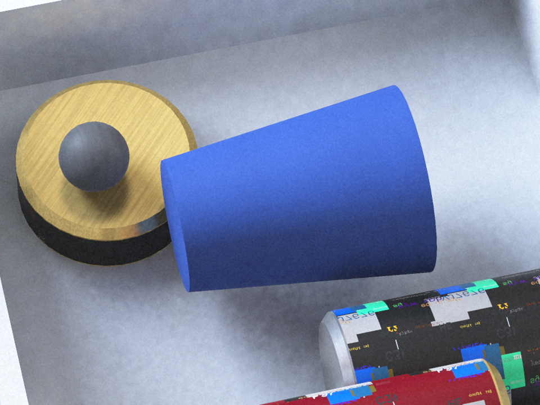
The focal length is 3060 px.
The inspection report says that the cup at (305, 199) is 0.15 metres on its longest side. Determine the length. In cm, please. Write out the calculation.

True size = 15.0 cm (as stated)
Answer: 15.0 cm
